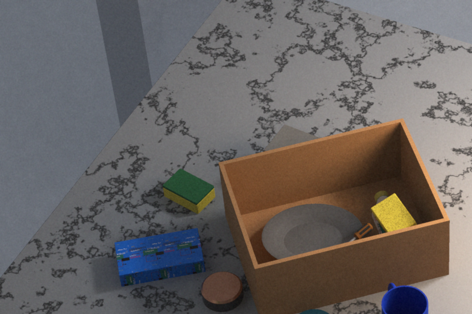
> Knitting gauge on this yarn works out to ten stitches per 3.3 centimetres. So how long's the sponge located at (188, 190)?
around 10 centimetres
